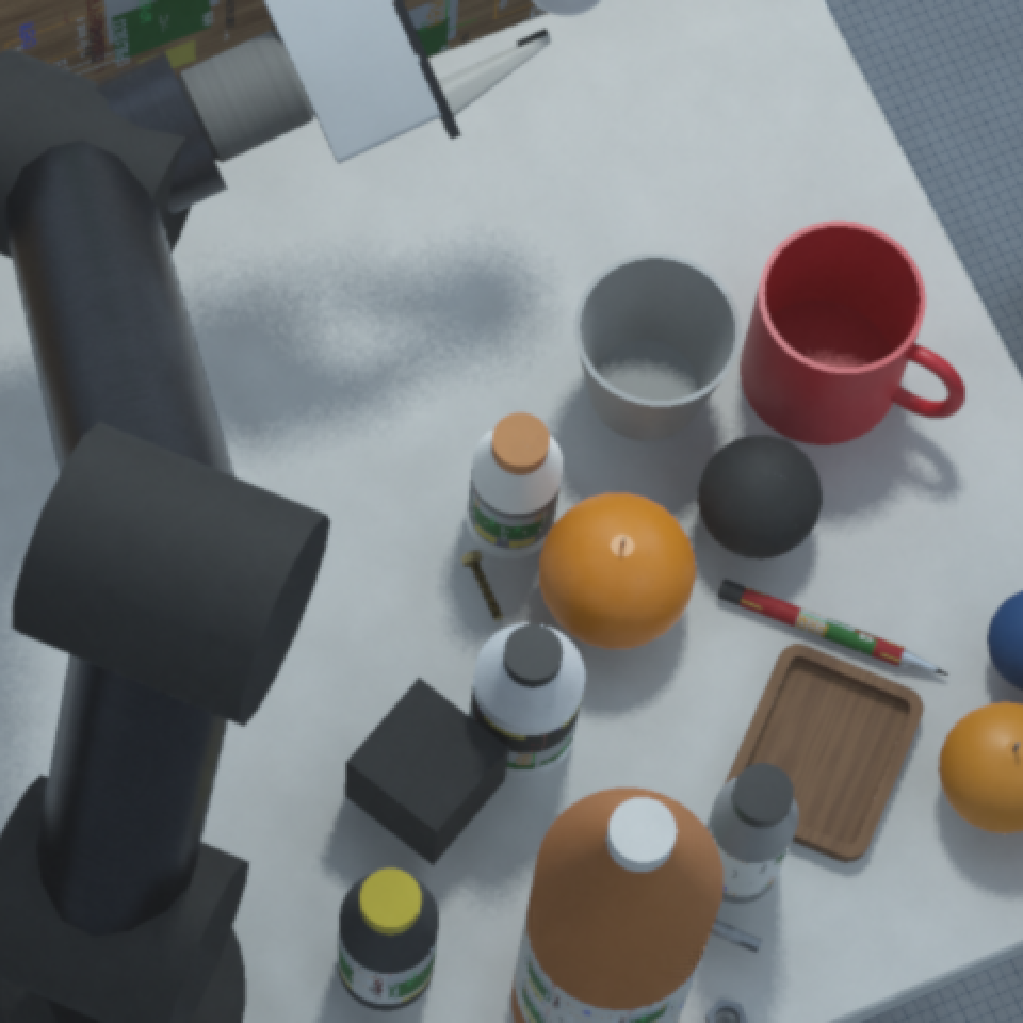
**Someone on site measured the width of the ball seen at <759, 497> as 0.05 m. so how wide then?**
0.05 m

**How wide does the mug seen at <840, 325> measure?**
0.08 m

